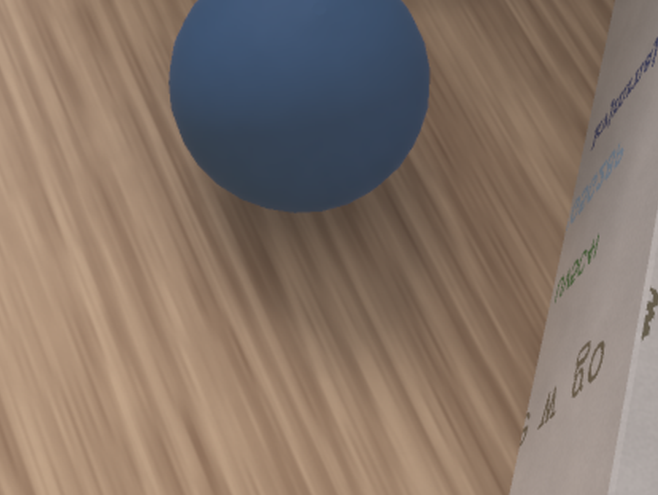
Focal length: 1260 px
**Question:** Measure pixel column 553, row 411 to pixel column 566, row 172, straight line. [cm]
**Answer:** 7.3

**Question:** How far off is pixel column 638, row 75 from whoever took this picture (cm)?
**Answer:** 27.7

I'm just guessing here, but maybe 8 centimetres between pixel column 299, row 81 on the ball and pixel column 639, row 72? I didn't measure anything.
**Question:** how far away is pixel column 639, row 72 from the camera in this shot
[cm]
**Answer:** 27.7

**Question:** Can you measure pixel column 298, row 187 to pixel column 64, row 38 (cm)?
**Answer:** 8.2

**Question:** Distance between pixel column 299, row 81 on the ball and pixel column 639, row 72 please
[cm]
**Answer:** 8.1

